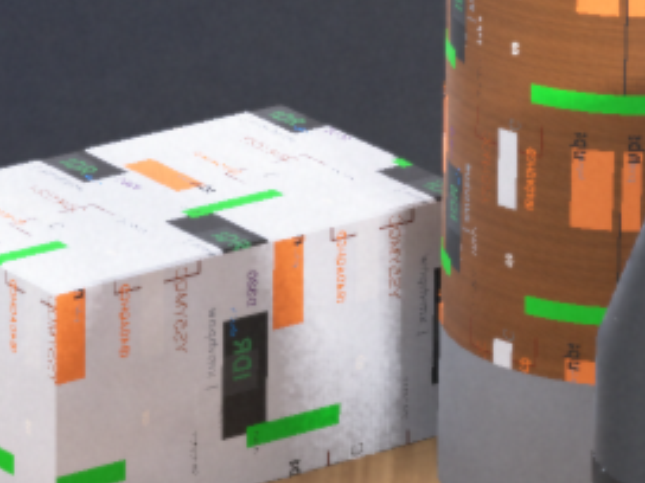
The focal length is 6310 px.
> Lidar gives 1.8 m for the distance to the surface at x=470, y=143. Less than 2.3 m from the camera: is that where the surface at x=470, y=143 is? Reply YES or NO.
YES
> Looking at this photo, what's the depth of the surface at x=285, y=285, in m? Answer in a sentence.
It's 1.8 m away.
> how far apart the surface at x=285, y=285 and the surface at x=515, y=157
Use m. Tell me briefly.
0.1 m
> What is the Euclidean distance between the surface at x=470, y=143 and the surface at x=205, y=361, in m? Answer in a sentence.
It comes to 0.1 m.
